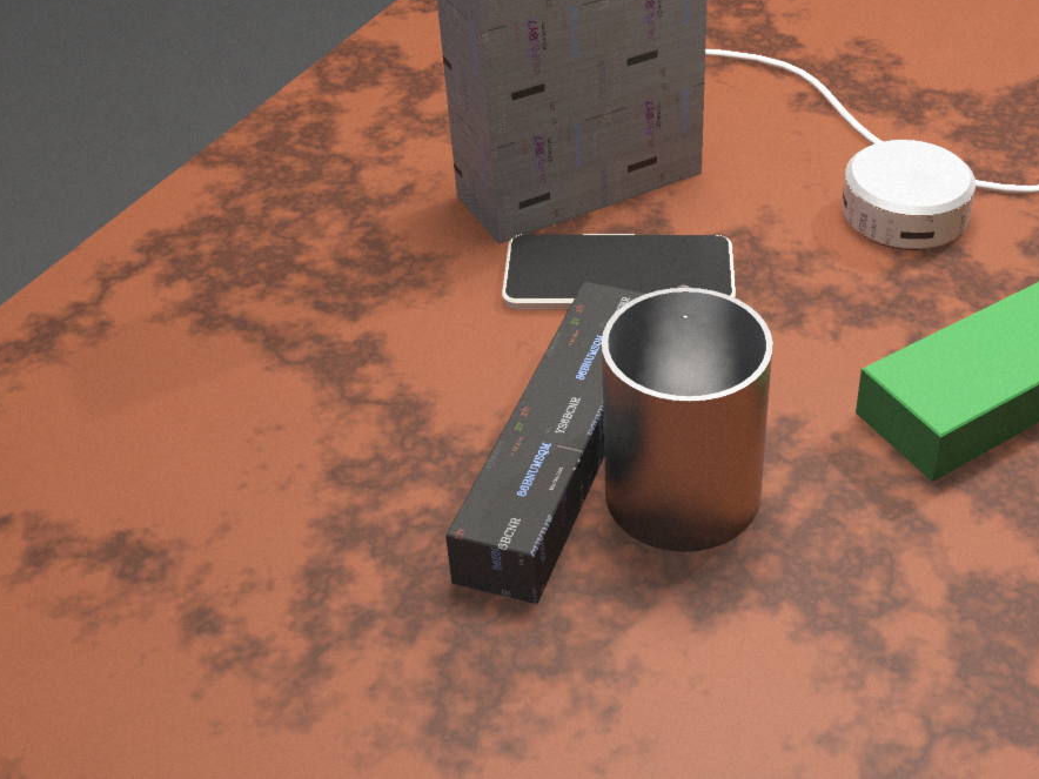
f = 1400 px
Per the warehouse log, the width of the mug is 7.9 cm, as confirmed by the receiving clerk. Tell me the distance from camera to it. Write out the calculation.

Real size ≈ 7.9 cm (from the question)
Edges: (603, 418), (766, 418)
Size in the image = 766 - 603 = 163 px
Distance from the camera = focal length * real size / size in the image = 1400 * 7.9 / 163 = 67.9 cm
